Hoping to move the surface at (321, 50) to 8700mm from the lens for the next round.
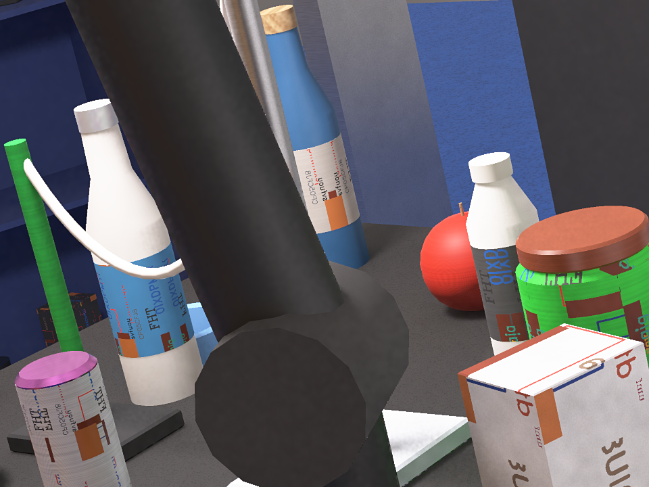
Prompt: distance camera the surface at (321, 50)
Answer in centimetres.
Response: 409.6 cm

